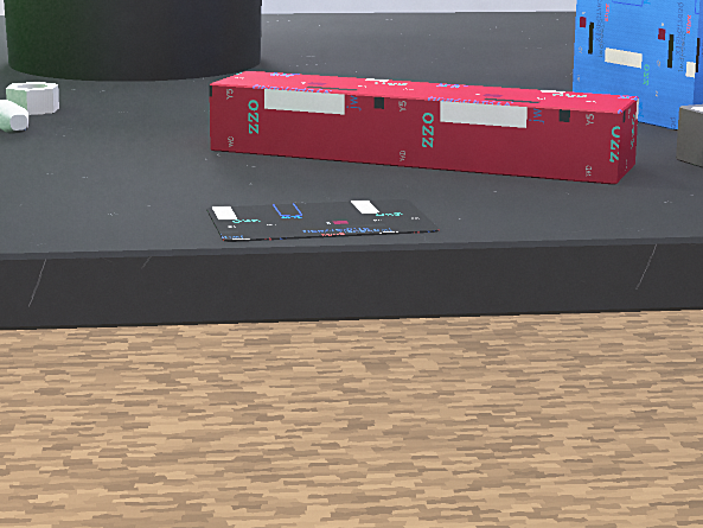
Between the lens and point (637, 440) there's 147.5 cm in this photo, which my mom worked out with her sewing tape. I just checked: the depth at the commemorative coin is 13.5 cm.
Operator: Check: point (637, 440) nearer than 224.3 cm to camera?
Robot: yes
